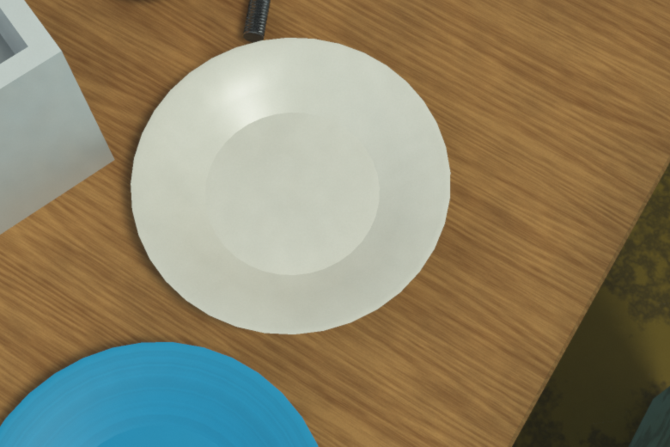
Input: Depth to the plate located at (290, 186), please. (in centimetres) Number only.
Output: 58.3
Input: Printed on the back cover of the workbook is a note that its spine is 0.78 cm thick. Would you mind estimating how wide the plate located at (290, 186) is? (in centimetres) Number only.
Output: 16.1
